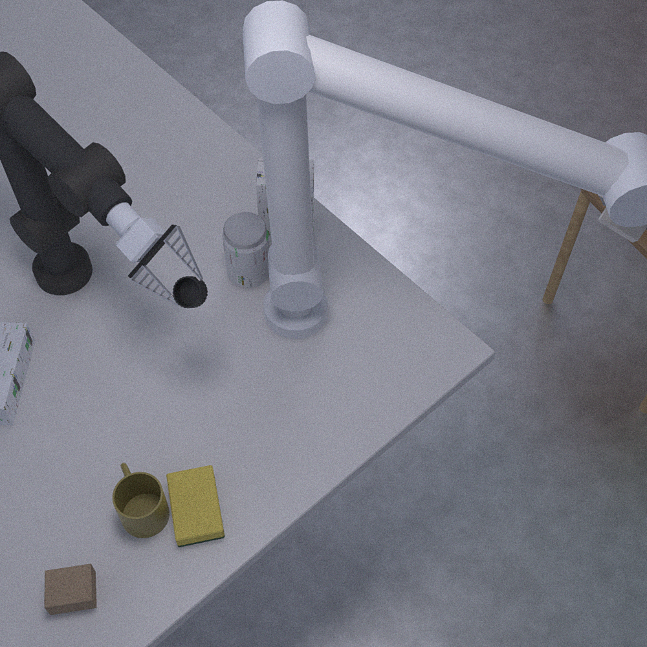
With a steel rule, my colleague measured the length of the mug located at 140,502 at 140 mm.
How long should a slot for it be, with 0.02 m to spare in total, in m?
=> It works out to 0.16 m.
